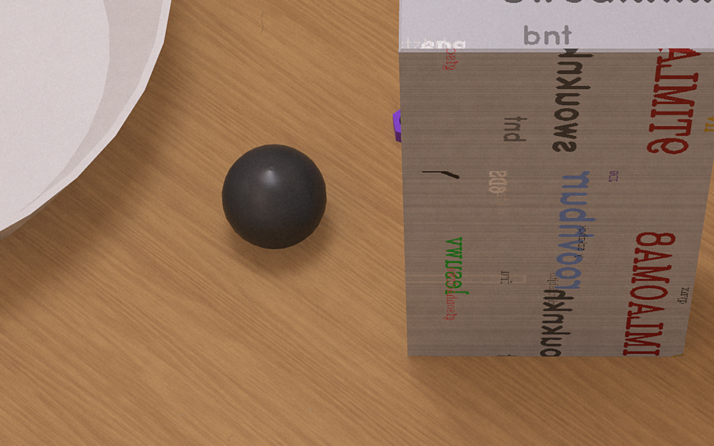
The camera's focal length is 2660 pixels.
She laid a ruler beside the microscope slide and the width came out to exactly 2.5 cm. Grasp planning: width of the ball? 3.6 cm.
